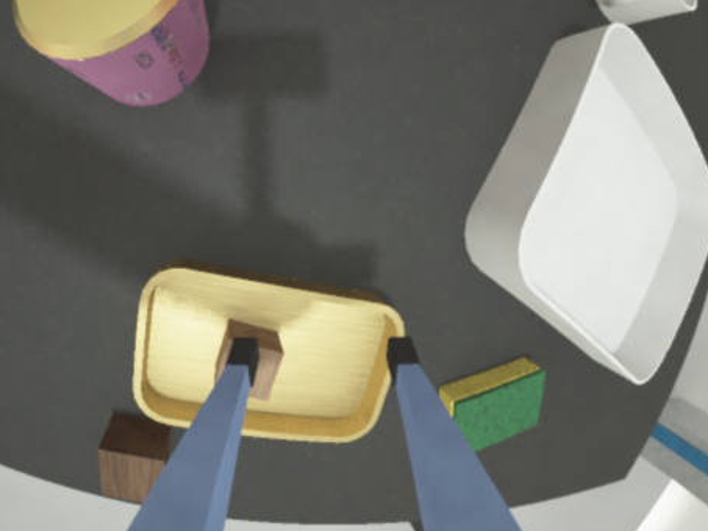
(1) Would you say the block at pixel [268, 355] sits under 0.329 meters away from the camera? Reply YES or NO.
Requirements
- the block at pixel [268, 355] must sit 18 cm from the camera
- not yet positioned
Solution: YES
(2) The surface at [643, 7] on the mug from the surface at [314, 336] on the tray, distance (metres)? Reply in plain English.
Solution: It comes to 0.41 meters.
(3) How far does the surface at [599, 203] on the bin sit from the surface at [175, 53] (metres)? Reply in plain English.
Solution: Estimated: 0.351 meters.
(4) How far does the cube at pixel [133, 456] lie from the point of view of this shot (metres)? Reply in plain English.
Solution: It's roughly 0.197 meters from the lens.
